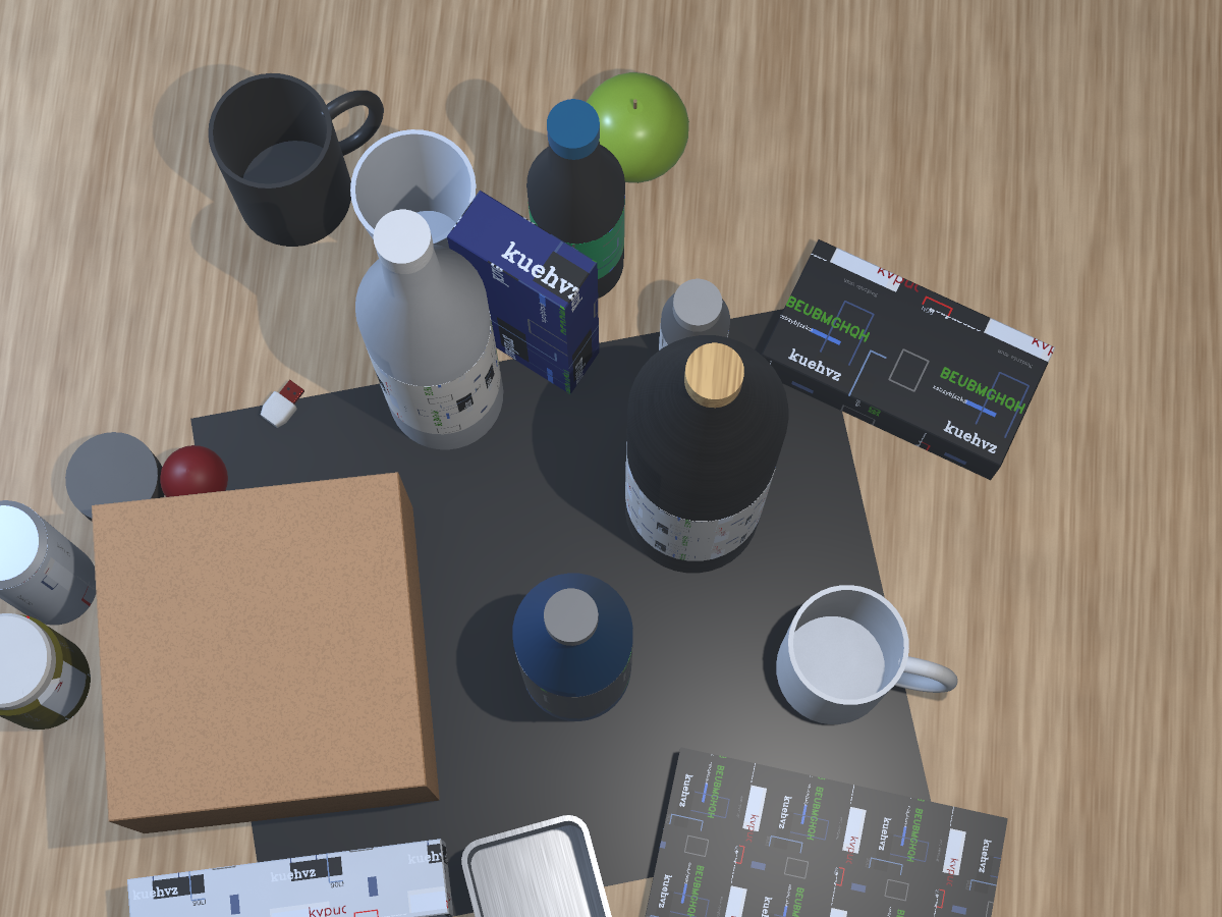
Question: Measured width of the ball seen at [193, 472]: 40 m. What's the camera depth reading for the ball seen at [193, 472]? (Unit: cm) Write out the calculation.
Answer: 40 m can't be right, so I'll go by the picture.
True size ≈ 4.0 cm
Endpoints: (161, 473), (225, 466)
Apparent size = √((225 − 161)² + (473 − 466)²) = 64 px
Focal length ≈ 2120 px
Distance = focal length × true size / apparent size = 2120 × 4.0 / 64 = 132.5 cm
